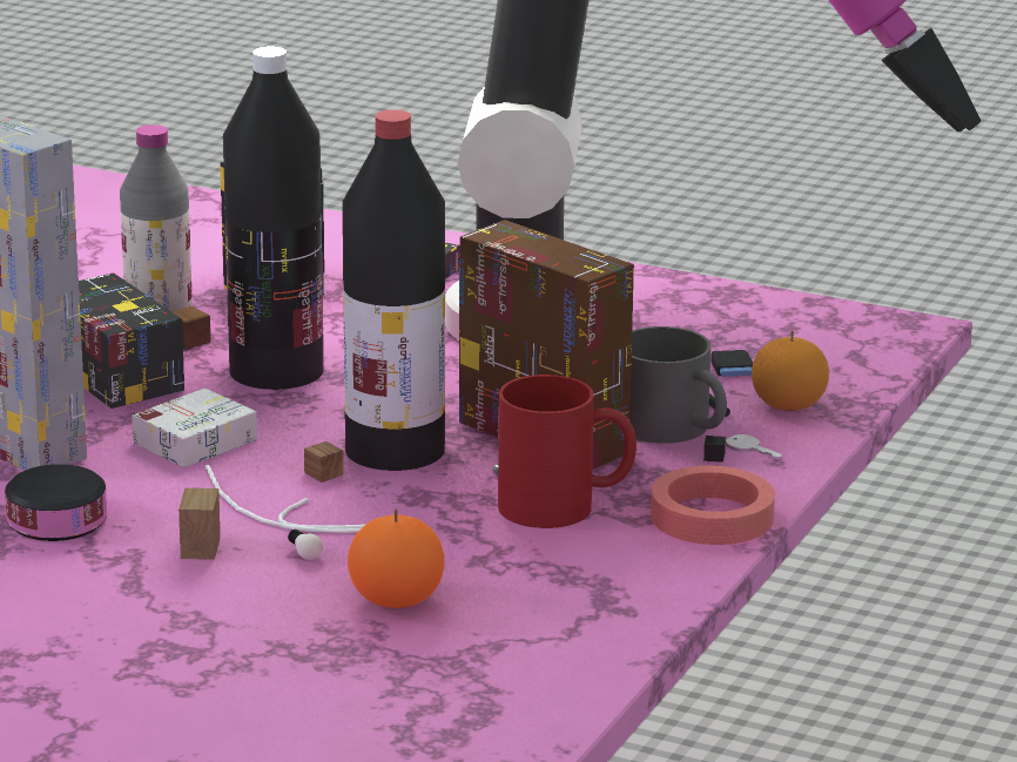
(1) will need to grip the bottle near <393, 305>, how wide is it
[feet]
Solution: 0.3ft
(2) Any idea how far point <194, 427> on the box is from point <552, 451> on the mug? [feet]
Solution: 1.1ft
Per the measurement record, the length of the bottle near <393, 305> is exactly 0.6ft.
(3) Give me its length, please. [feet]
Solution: 0.6ft
